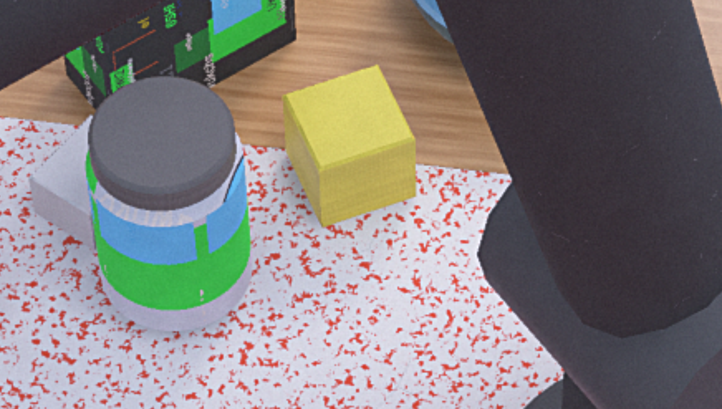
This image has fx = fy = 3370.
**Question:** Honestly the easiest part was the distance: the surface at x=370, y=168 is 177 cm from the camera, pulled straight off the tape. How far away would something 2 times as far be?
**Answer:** 354 cm

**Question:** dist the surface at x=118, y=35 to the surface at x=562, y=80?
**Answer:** 56.4 cm

